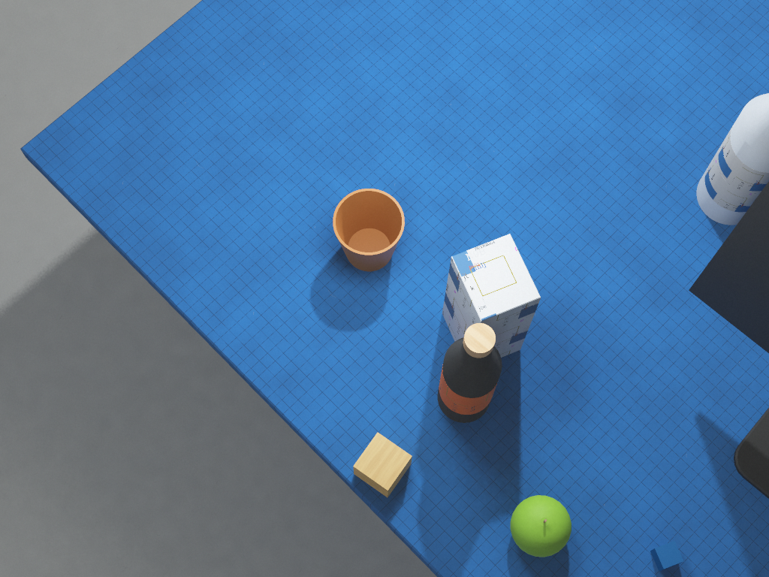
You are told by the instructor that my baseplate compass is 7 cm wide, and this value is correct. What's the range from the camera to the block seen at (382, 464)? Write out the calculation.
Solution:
Real span ≈ 4.8 cm
Edge pixels: (364, 451), (401, 477)
Span in pixels = √((401 − 364)² + (477 − 451)²) = 45 px
Focal length ≈ 1230 px
Distance from the camera = focal length × real span ÷ span in pixels = 1230 × 4.8 ÷ 45 = 131.2 cm
